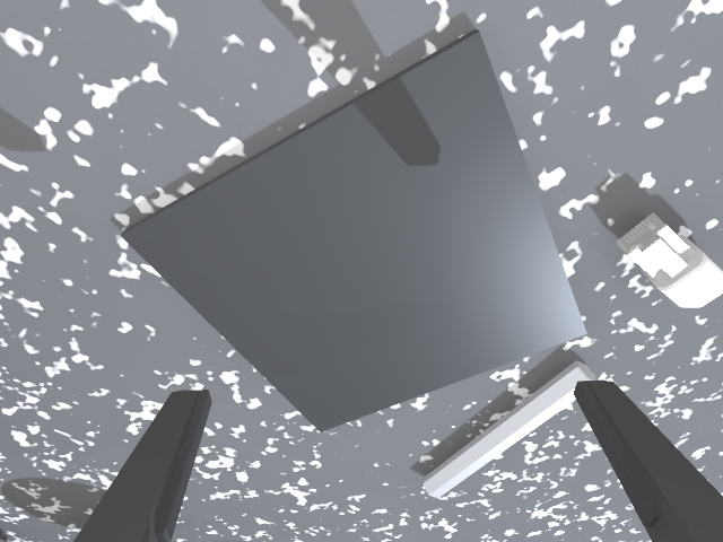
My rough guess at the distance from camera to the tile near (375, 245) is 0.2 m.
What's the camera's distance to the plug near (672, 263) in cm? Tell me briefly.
Estimated at 12.3 cm.
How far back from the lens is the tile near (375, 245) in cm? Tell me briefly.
That's 12.7 cm.
